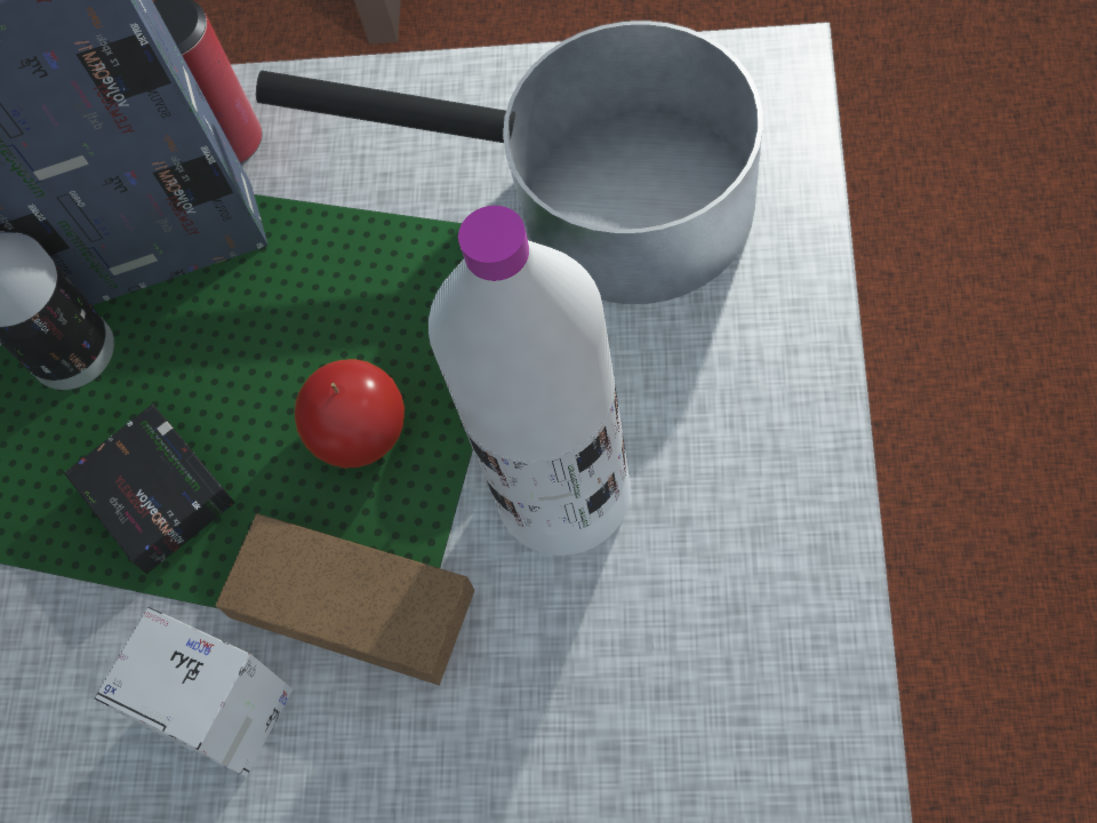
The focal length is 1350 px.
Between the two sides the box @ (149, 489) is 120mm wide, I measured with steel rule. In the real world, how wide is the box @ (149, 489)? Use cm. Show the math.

True span = 12.0 cm (from the question)
There's nothing to calculate: the width is 12.0 cm.
